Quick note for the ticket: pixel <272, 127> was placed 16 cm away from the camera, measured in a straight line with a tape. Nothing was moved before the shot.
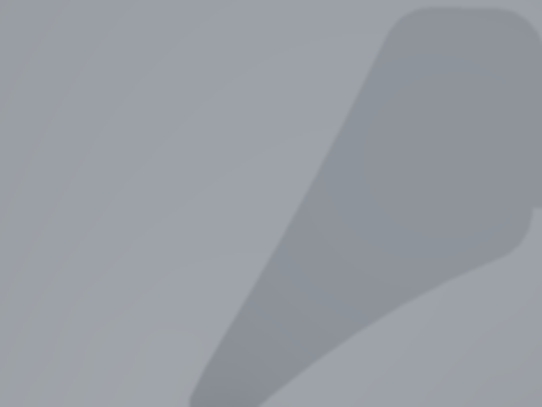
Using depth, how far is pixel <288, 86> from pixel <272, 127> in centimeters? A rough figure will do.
1 cm

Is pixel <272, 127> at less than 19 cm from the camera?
yes

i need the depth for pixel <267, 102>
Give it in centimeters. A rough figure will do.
16 cm

